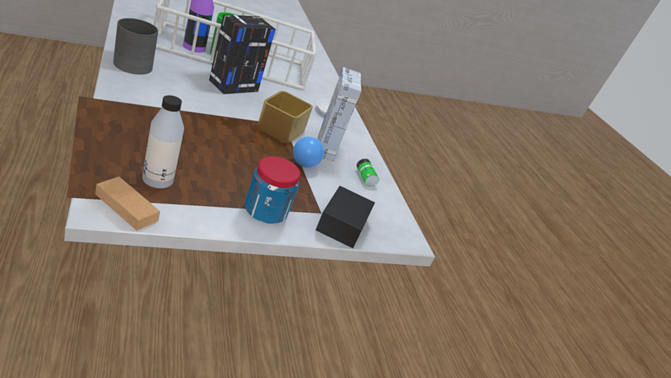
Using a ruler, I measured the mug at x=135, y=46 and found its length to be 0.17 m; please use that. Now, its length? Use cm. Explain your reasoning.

Physical size = 17.0 cm (your figure)
Answer: 17.0 cm
